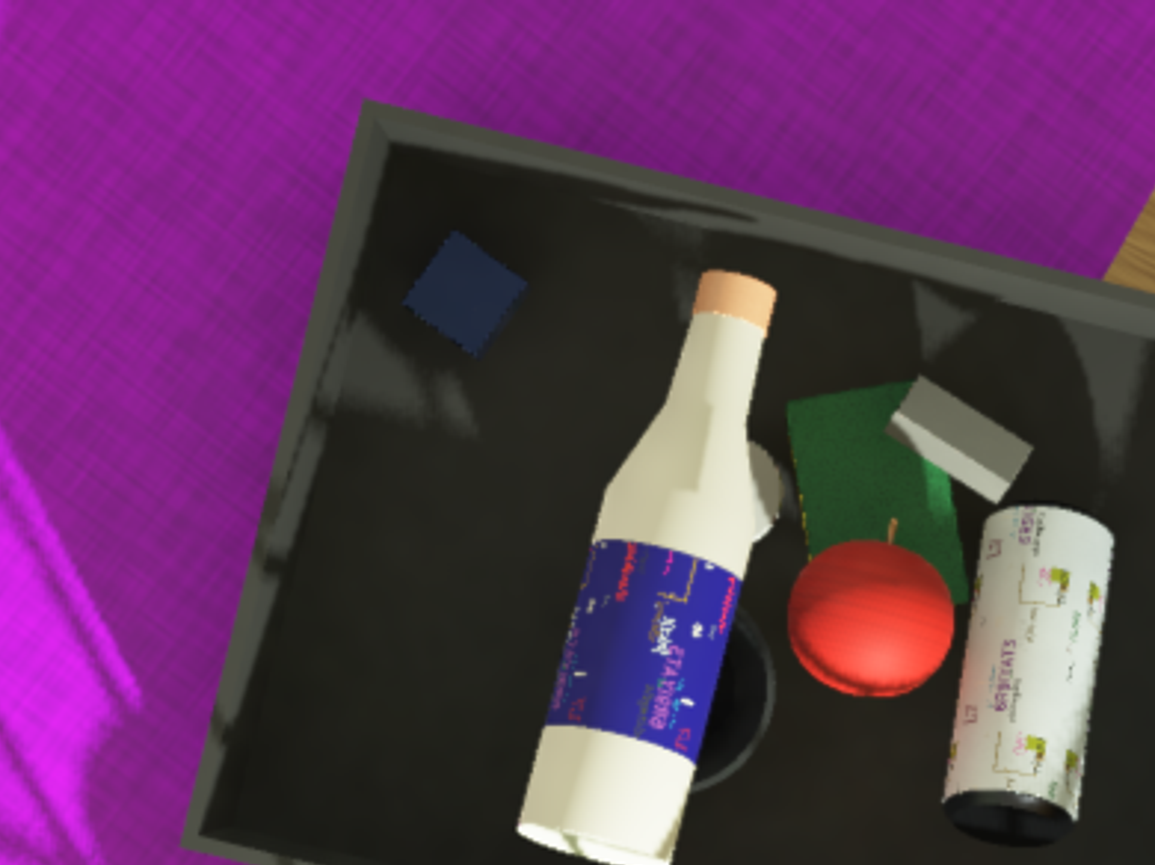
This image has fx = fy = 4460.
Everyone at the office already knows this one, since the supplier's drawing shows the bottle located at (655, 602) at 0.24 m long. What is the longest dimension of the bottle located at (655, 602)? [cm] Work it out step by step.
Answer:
True size = 24.0 cm (as stated)
No estimate is needed, so the answer is 24.0 cm.
